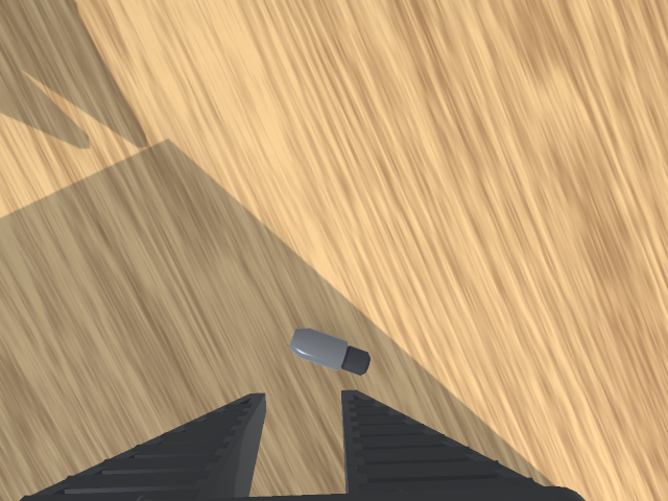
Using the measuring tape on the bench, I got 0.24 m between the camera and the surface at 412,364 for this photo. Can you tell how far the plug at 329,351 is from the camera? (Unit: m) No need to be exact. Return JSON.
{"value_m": 0.22}
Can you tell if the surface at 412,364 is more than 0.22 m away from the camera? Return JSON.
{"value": true}
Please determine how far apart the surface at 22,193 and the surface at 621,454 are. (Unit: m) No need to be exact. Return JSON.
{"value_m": 0.41}
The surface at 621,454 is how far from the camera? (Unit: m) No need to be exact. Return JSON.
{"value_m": 0.25}
